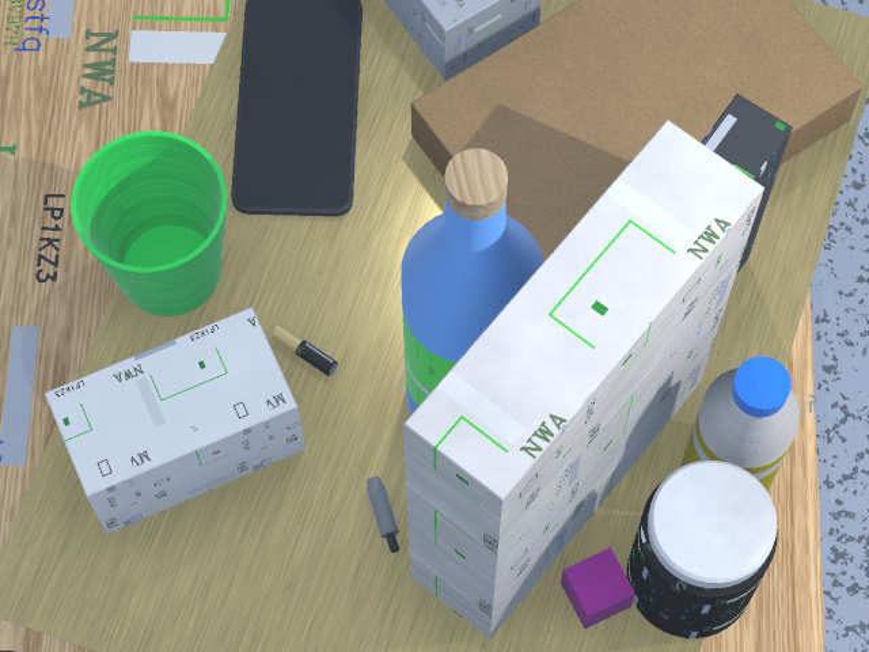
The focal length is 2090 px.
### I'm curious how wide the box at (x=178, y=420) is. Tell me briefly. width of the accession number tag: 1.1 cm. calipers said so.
Around 12.7 cm, I'd say.

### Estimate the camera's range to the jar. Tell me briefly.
111 cm from the camera.

